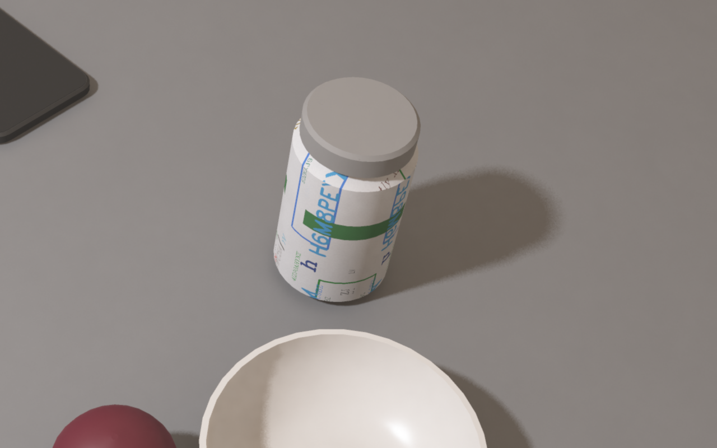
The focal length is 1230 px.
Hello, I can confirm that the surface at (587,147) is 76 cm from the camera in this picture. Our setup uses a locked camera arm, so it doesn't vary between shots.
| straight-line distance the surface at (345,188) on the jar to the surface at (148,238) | 13.6 cm |
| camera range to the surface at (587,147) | 76 cm |
